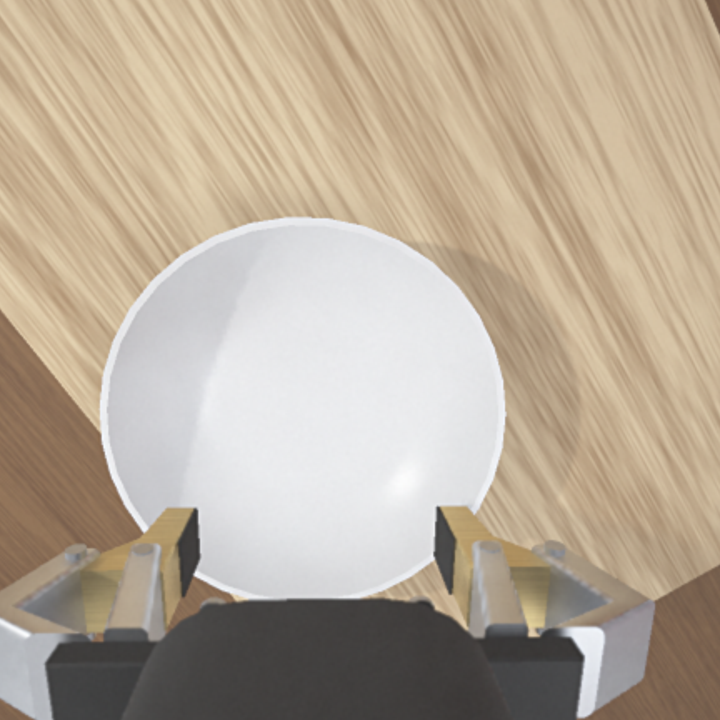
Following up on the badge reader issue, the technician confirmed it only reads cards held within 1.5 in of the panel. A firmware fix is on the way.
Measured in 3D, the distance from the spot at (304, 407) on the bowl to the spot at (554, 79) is 7 in.
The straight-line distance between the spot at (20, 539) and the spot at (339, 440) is 7 in.
